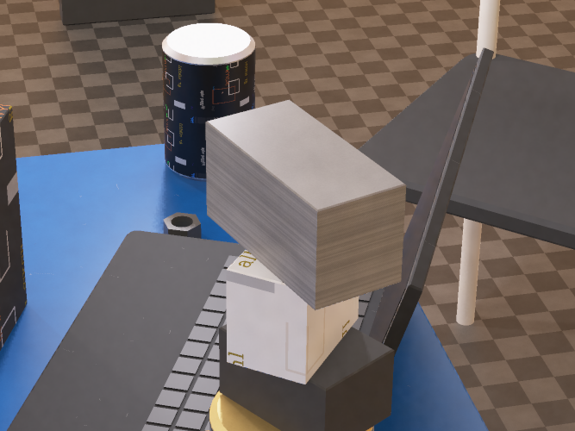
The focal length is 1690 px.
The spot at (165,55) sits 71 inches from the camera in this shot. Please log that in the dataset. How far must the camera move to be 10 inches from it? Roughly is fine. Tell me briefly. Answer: That would be 61 inches.
